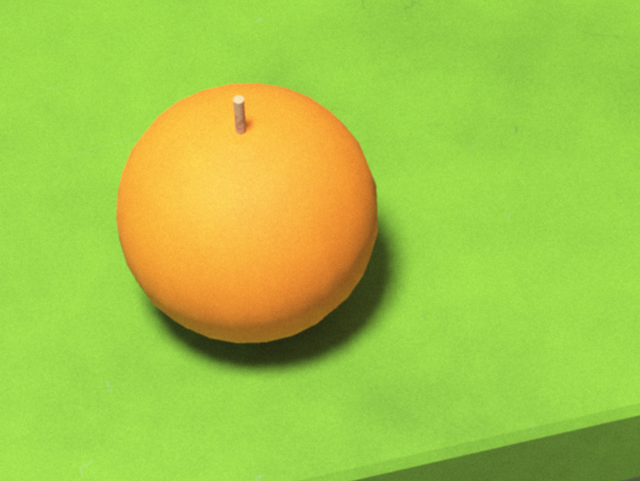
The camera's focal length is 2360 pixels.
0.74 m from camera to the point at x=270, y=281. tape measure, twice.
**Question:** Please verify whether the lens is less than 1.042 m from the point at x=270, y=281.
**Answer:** Yes

